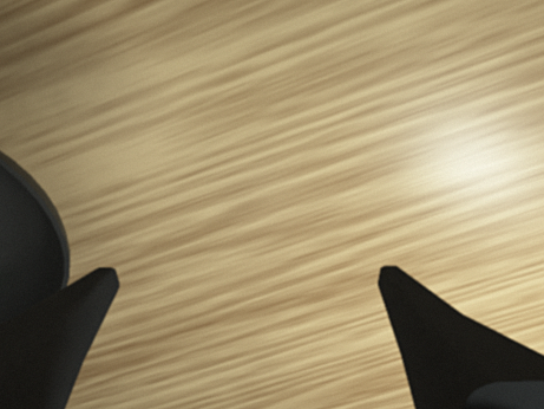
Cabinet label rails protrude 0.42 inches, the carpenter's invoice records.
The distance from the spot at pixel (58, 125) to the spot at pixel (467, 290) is 13 inches.
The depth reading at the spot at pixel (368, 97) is 8 inches.
